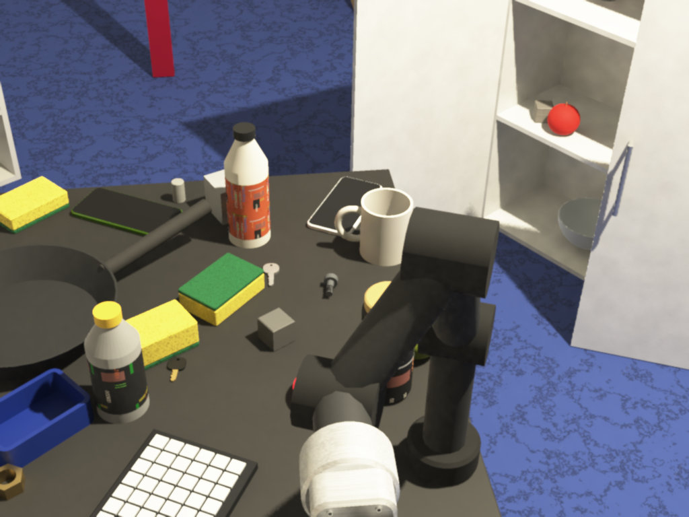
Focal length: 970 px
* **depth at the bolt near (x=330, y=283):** 131 centimeters
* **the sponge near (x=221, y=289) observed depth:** 127 centimeters
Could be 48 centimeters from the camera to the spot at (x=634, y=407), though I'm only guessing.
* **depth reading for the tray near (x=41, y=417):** 113 centimeters
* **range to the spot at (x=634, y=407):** 205 centimeters
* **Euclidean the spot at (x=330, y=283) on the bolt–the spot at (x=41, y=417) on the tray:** 41 centimeters
